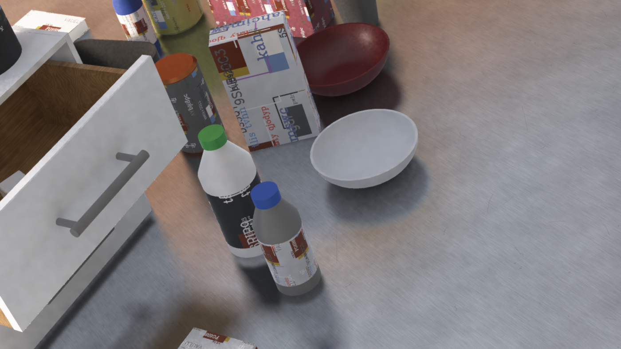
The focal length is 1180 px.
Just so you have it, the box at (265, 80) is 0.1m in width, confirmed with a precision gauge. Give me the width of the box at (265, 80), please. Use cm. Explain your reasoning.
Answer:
Actual size ≈ 10.0 cm (given)
So the width is 10.0 cm.
